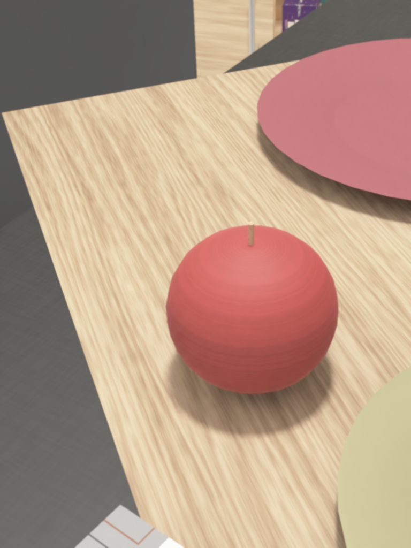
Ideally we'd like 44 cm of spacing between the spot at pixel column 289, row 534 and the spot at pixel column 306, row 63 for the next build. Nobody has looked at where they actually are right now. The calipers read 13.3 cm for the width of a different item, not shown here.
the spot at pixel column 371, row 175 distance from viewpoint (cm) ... 50.2
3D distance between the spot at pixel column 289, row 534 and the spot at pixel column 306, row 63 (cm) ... 41.4
